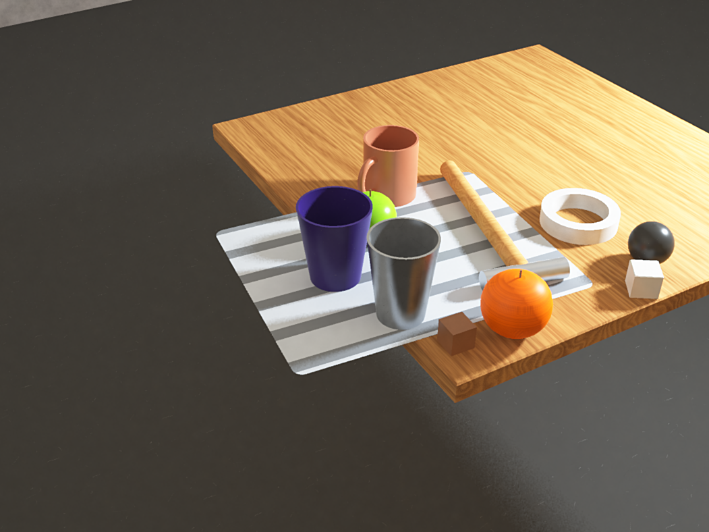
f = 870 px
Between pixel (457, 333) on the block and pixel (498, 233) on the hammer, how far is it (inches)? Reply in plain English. Between pixel (498, 233) on the hammer and pixel (457, 333) on the block, the distance is 8.5 in.
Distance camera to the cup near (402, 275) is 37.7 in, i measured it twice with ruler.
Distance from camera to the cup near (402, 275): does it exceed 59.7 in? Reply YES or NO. NO
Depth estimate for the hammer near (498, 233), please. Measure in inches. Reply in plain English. Measured from the camera, the hammer near (498, 233) is 44.5 in away.
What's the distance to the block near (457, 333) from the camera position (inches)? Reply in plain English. The distance between the lens and the block near (457, 333) is 38 in.
